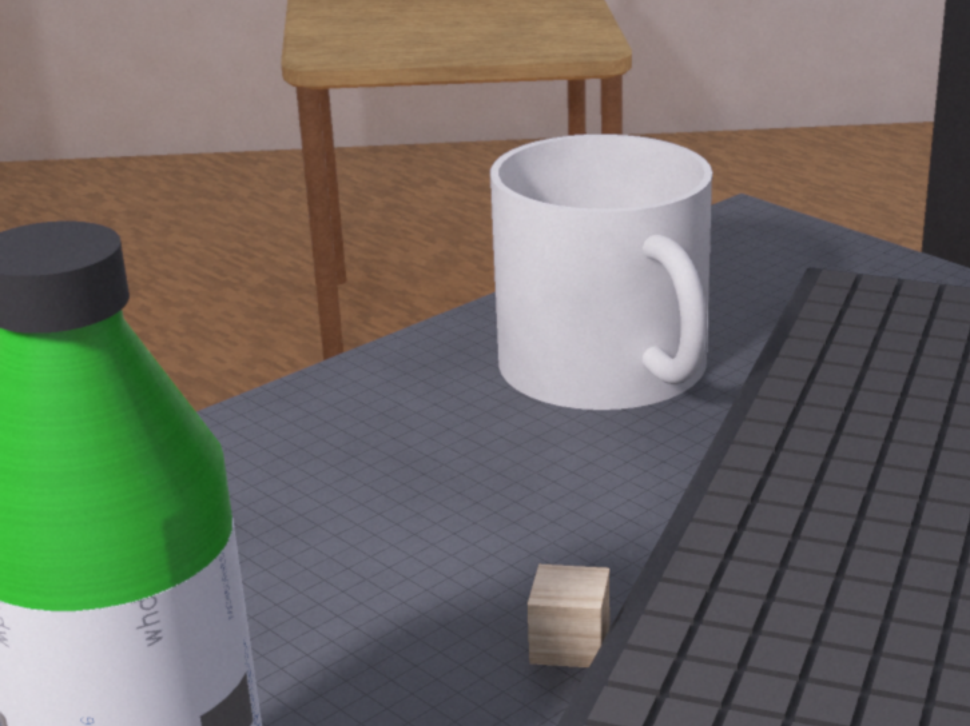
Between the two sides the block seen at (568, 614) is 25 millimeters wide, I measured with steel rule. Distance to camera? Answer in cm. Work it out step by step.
Real size ≈ 2.5 cm, as given
Edge pixels: (528, 615), (608, 615)
Size in the image = 608 - 528 = 80 px
Focal length ≈ 1640 px
Distance = focal length · real size / size in the image = 1640 · 2.5 / 80 = 51.2 cm
